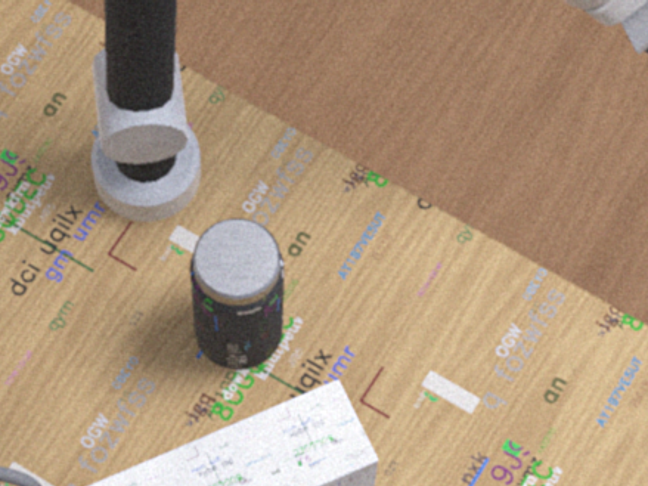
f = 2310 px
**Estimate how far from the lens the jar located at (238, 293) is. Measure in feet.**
About 5ft.

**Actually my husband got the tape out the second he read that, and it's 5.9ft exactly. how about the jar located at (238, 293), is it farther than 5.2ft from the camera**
Yes.

